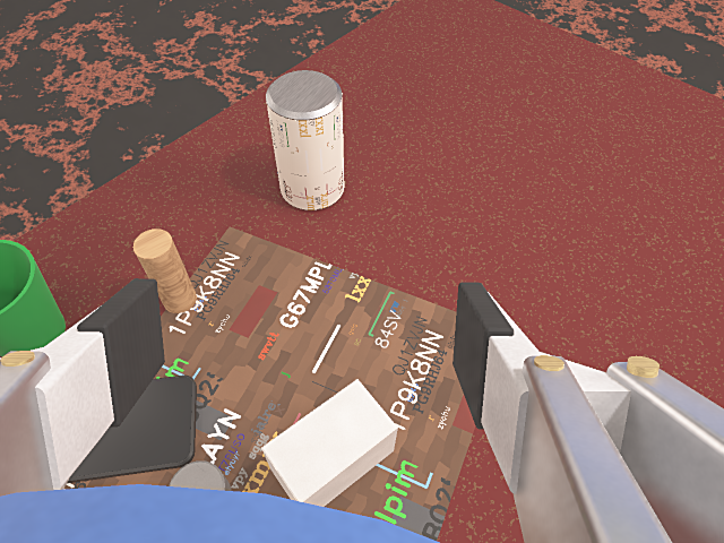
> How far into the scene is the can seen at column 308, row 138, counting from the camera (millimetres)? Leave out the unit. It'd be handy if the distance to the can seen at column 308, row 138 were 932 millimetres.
475
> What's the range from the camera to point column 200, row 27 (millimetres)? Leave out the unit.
1810
